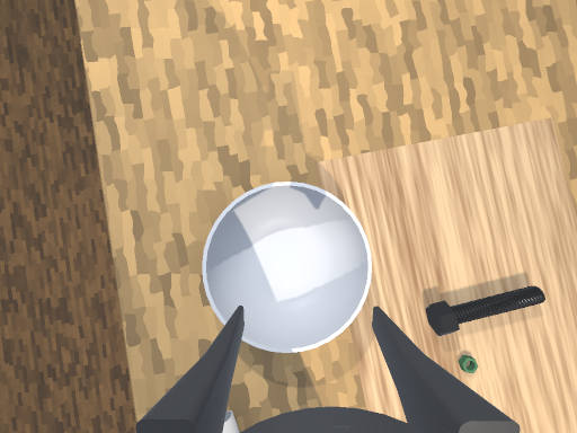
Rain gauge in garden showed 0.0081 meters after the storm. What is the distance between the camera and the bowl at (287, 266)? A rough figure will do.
Approx. 0.26 meters
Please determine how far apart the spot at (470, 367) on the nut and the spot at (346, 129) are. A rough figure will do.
Approx. 0.25 meters
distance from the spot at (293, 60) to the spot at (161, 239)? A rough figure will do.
Approx. 0.21 meters
